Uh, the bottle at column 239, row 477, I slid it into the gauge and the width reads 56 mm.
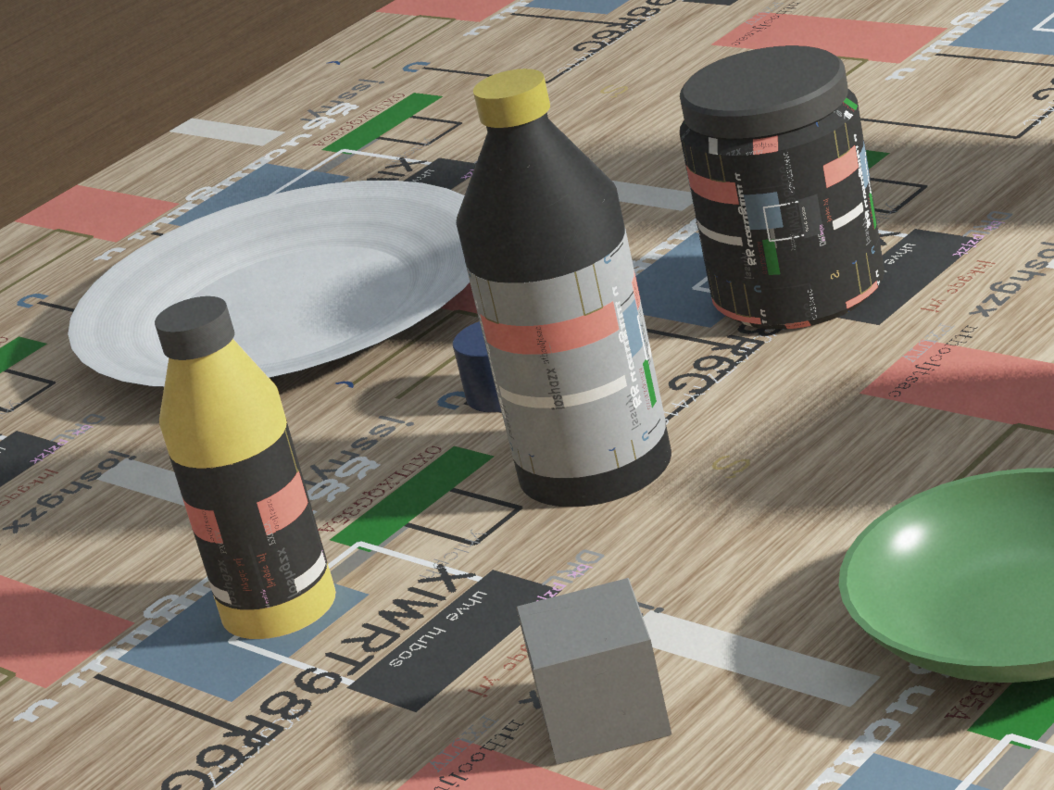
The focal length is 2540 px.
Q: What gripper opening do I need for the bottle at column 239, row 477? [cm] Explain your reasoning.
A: Actual size ≈ 5.6 cm (your figure)
So the width is 5.6 cm.
